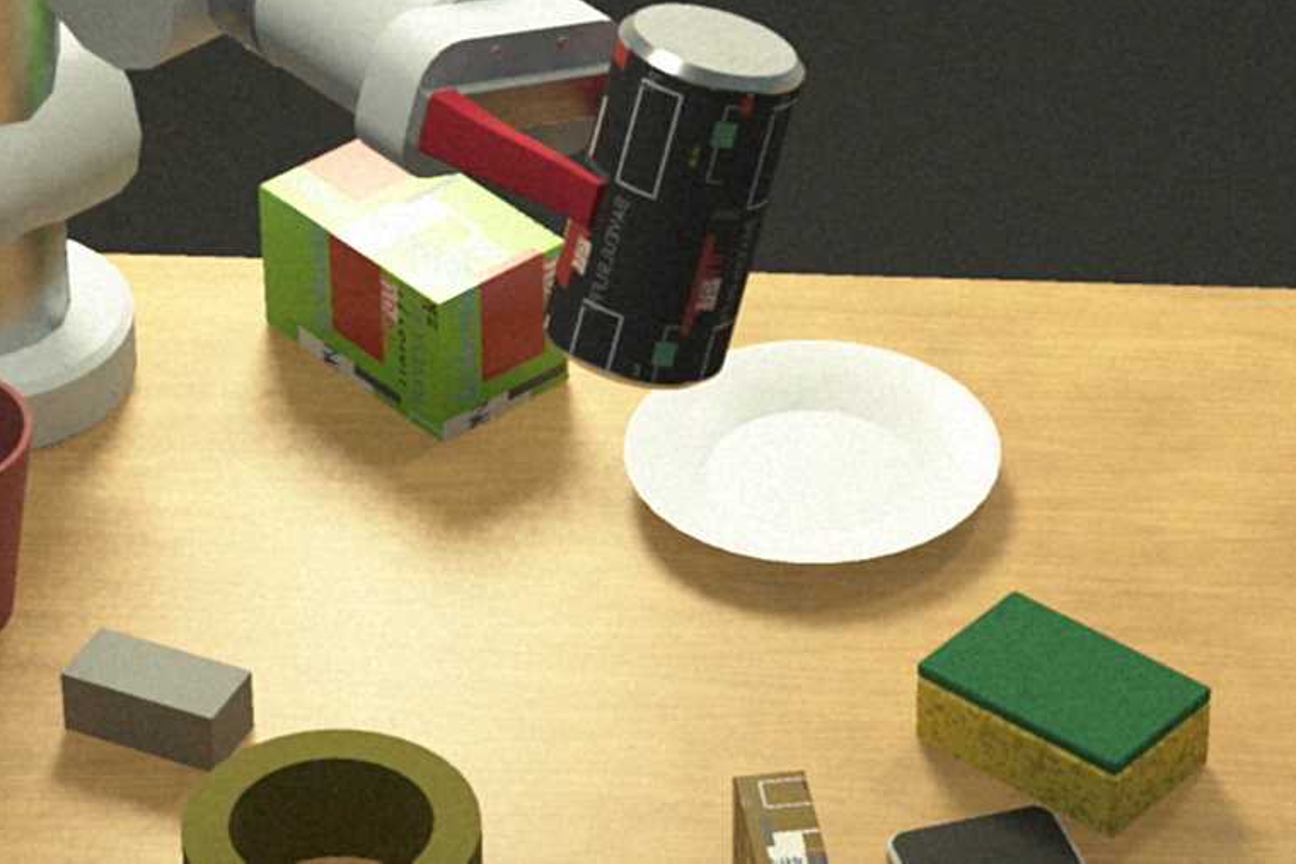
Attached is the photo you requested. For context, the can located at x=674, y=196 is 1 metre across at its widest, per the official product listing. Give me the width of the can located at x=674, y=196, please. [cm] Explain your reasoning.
1 metre can't be right, so I'll go by the picture.
Depth ≈ 211.9 cm
Endpoints: (598, 178), (763, 222)
Size in pixels = √((763 − 598)² + (222 − 178)²) = 171 px
Focal length ≈ 6130 px
True size = depth × size in pixels / focal length = 211.9 × 171 / 6130 = 5.9 cm
